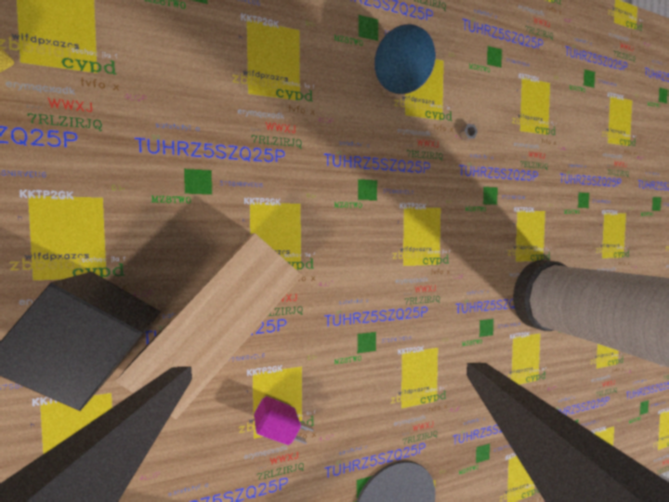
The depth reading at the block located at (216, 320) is 24 cm.
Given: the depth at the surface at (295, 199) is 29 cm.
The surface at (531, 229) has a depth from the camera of 39 cm.
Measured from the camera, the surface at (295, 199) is 29 cm away.
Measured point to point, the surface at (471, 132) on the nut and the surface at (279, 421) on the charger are 36 cm apart.
